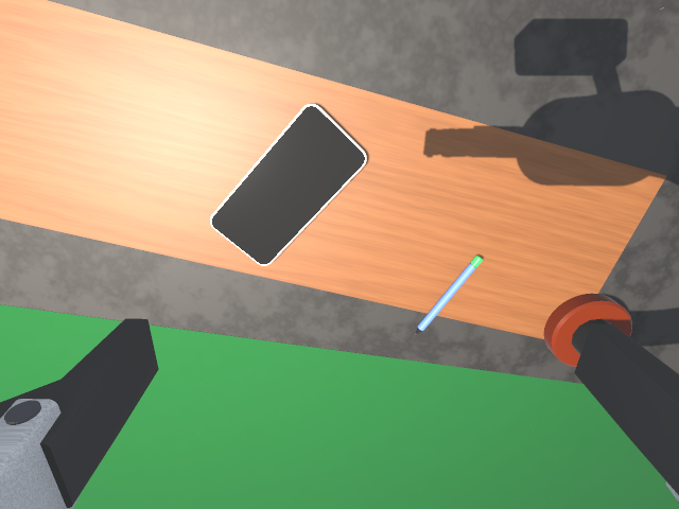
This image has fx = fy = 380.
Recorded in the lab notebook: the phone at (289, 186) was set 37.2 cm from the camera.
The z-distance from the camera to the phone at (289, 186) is 37.2 cm.
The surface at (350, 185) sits 38.1 cm from the camera.
